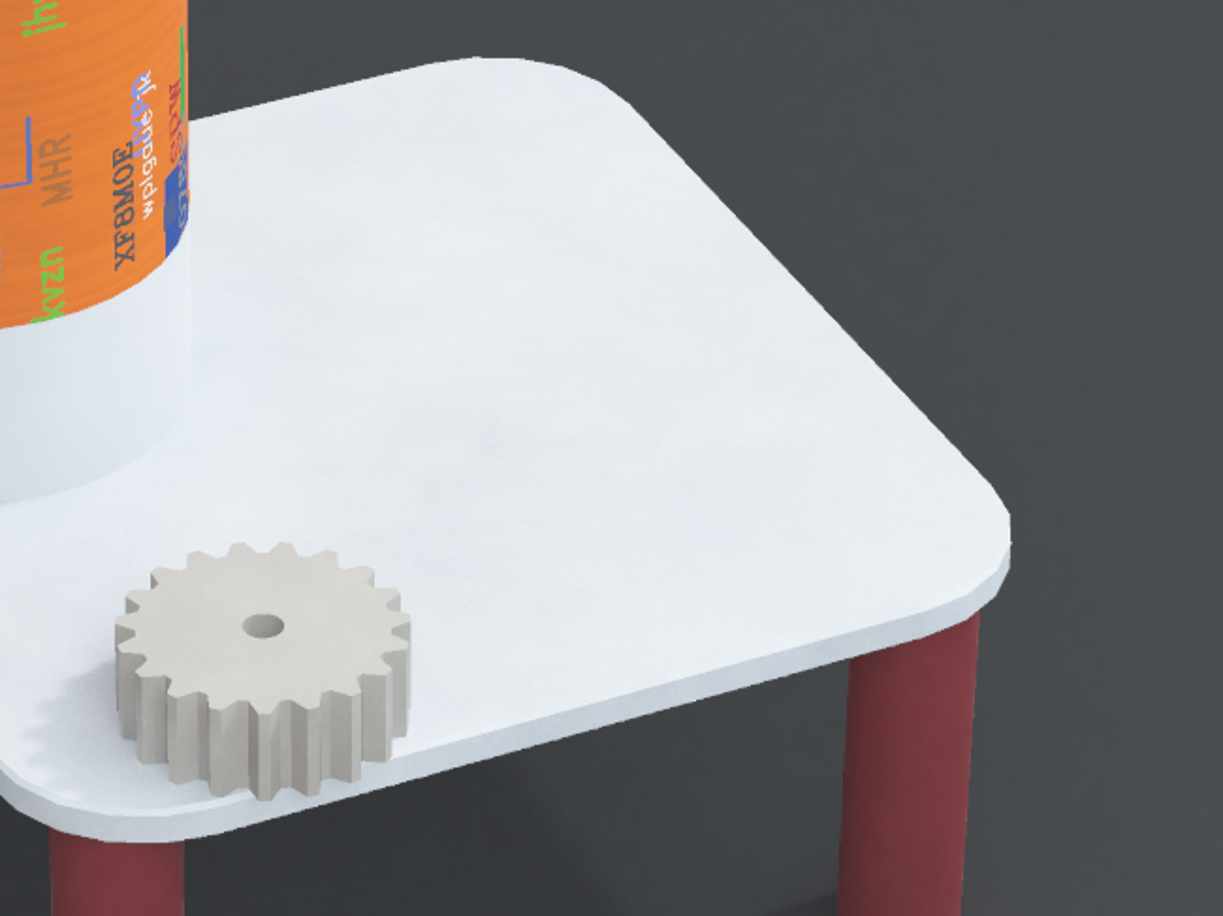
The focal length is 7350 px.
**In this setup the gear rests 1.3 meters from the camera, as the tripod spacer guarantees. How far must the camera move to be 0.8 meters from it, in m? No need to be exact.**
0.5 meters

